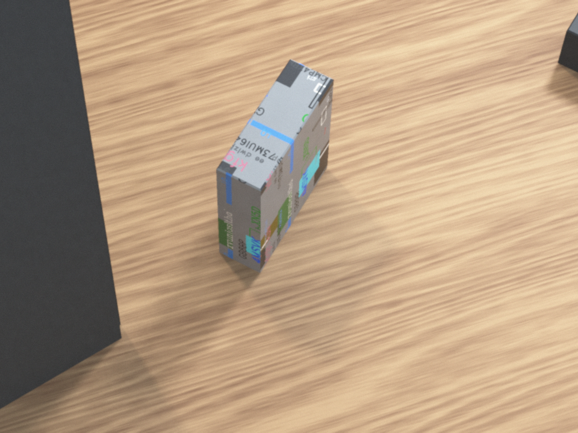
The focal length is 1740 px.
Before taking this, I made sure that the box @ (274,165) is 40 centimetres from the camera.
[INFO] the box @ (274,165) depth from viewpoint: 40 centimetres
